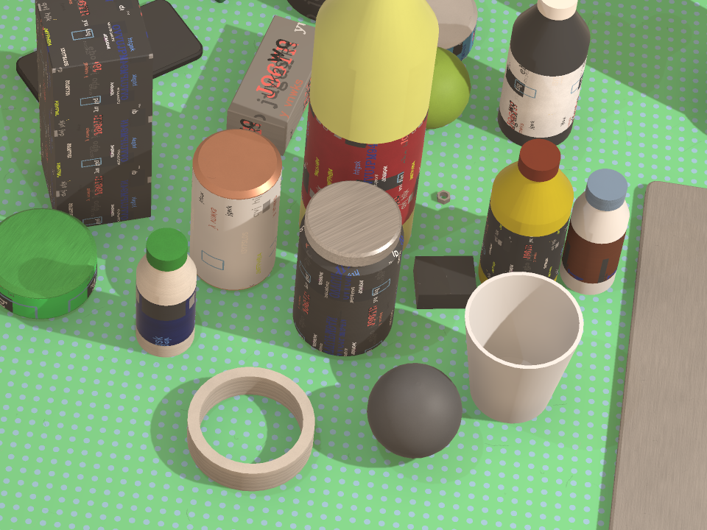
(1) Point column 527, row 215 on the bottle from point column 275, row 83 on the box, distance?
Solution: 0.27 m
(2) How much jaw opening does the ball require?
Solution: 0.07 m
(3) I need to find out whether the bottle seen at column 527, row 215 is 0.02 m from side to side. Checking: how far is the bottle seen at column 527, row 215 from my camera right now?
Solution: 2.02 m
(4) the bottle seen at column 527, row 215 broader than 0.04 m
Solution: Yes
